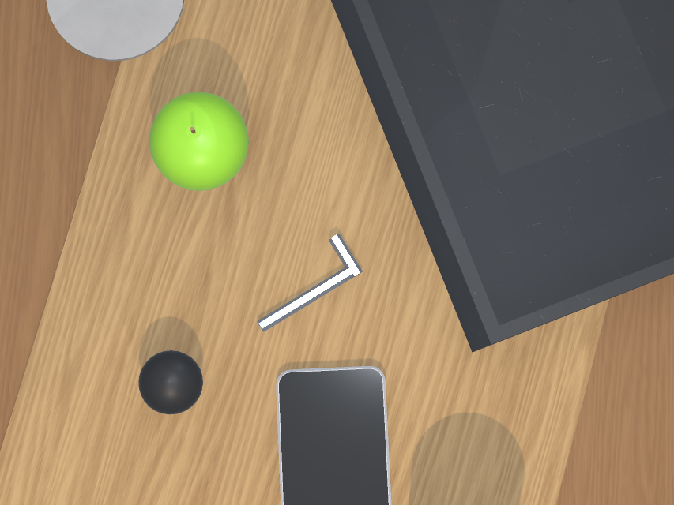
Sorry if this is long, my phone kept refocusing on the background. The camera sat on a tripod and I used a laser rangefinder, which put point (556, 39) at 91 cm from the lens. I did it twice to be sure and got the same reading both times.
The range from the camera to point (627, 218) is 89.4 cm.
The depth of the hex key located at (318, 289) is 88.6 cm.
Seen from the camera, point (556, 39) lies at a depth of 91 cm.
